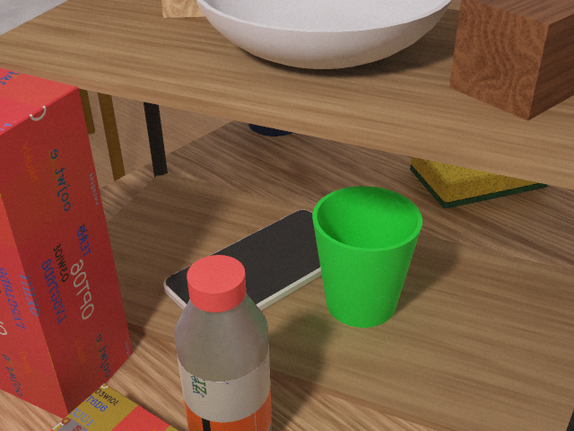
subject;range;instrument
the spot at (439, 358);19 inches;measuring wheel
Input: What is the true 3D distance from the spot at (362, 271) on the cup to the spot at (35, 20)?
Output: 10.9 inches
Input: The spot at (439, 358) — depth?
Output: 19 inches
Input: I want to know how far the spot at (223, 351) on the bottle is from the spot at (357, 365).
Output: 5.6 inches
